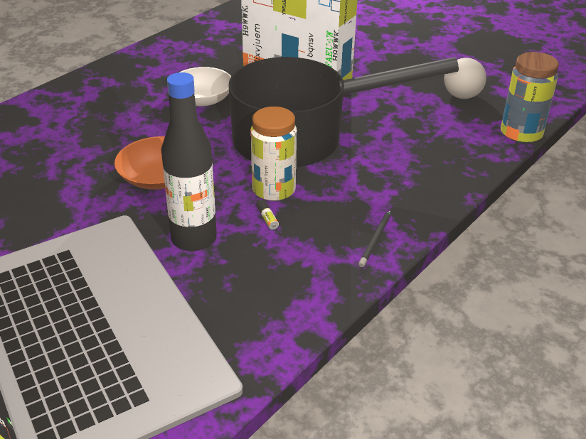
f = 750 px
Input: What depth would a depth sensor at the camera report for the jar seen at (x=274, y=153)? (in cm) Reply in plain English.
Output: Depth: 97.8cm.
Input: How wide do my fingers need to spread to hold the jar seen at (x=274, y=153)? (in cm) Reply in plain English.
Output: I'd say 5.9cm.
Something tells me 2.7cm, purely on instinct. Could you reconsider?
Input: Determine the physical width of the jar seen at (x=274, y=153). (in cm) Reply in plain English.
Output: Approximately 5.9cm.
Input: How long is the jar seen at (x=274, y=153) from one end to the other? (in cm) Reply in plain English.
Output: around 12.8cm
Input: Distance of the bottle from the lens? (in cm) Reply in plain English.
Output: It's roughly 87.7cm from the lens.
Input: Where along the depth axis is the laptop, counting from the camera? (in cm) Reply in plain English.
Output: The camera is 82cm from the laptop.
